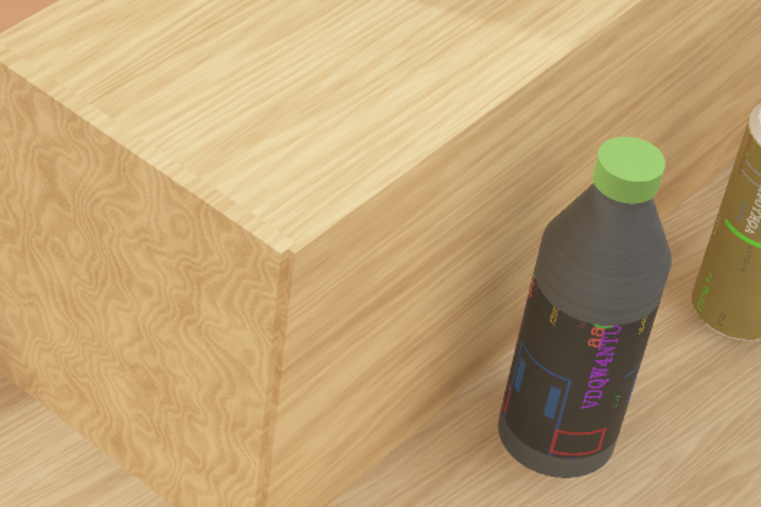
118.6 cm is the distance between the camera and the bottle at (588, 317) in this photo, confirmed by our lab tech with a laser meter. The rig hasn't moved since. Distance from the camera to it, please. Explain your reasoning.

Distance from the camera: about 118.6 cm, as given
No estimate is needed, so the answer is 118.6 cm.
